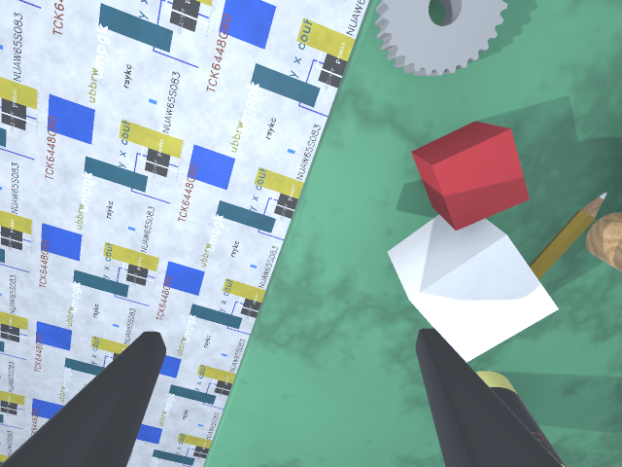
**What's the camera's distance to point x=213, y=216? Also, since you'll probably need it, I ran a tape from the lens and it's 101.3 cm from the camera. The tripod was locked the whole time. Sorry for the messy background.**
101.3 cm

